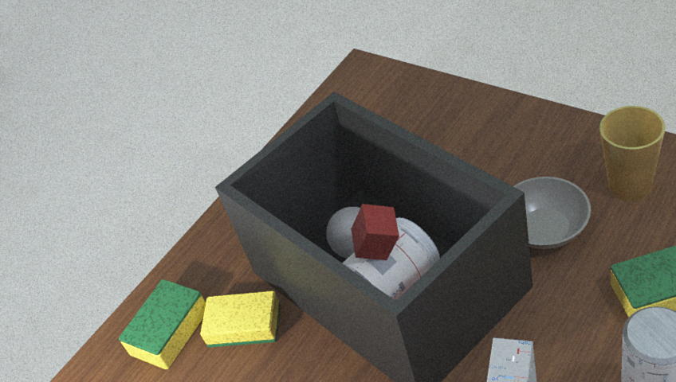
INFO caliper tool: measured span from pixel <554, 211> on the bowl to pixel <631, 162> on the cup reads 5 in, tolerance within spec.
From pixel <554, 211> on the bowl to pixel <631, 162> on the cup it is 5 in.
